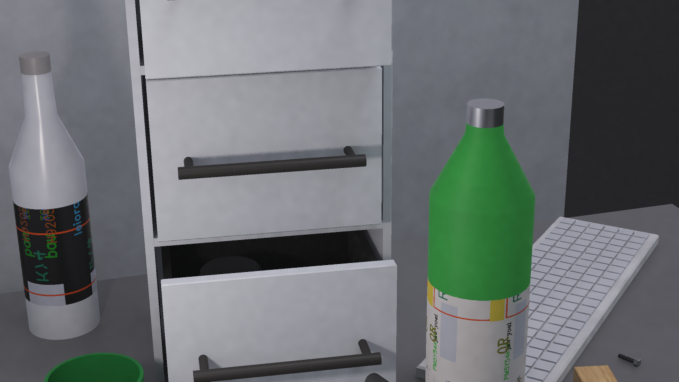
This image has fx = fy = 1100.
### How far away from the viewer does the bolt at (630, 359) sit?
111.2cm

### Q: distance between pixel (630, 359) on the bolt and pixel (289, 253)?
36.3cm

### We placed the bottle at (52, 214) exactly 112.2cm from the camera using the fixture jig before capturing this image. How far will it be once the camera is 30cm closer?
82.2cm

